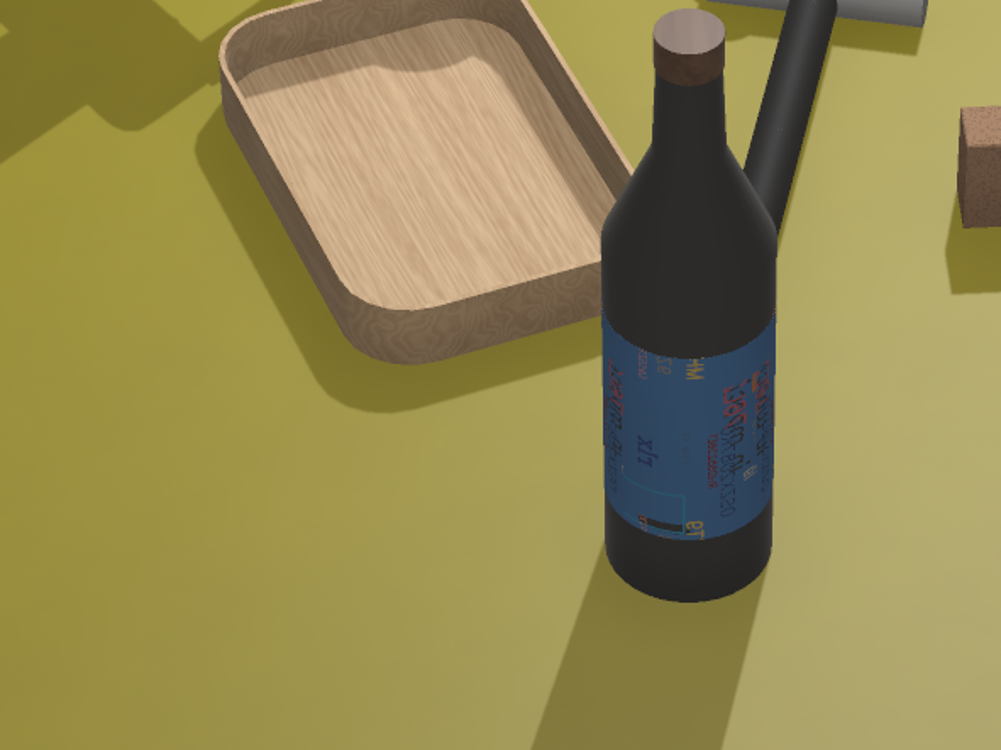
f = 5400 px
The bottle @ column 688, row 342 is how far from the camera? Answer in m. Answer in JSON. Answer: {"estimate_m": 2.31}
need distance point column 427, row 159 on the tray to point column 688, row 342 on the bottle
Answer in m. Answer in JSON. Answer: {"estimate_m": 0.36}
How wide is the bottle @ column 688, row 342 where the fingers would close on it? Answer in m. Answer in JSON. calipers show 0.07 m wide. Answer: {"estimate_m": 0.07}
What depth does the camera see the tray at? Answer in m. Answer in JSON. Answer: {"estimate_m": 2.48}
